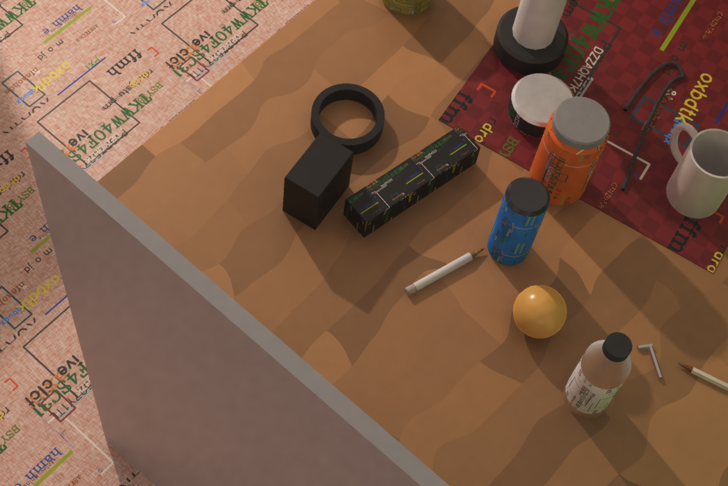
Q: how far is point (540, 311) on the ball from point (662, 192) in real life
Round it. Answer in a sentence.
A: The distance is about 0.3 meters.
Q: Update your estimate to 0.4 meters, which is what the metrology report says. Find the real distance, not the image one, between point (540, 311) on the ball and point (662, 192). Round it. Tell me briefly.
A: 0.4 meters
